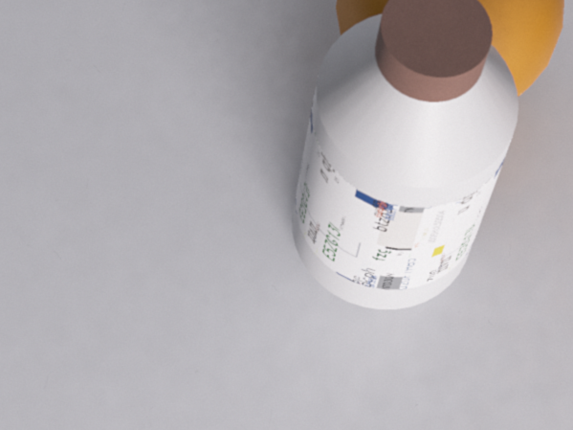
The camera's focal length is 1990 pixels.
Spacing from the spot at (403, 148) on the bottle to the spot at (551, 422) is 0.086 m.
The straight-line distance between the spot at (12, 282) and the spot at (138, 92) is 0.057 m.
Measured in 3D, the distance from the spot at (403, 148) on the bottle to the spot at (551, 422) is 0.086 m.
